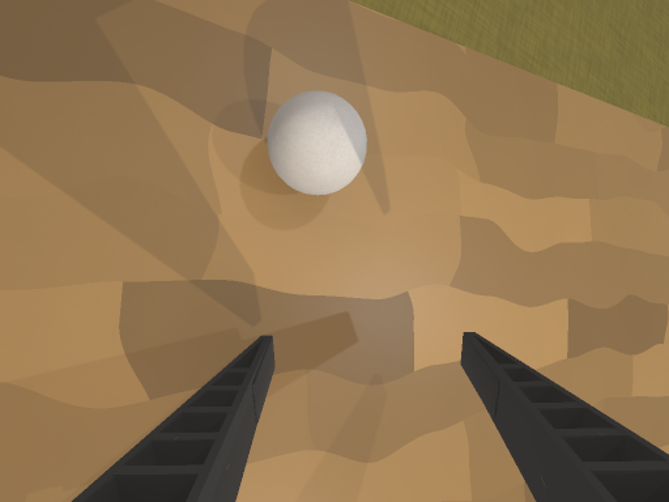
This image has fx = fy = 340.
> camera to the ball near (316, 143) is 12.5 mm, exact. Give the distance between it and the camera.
I think there's been a mix-up: it looks like 12.5 centimeters, not 12.5 mm.
